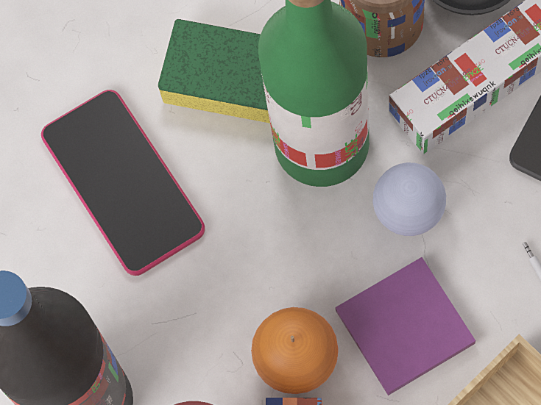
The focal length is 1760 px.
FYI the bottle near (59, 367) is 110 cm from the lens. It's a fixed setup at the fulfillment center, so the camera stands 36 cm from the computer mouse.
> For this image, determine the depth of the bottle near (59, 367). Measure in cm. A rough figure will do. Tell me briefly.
110 cm.
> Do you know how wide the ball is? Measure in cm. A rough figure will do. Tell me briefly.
5 cm
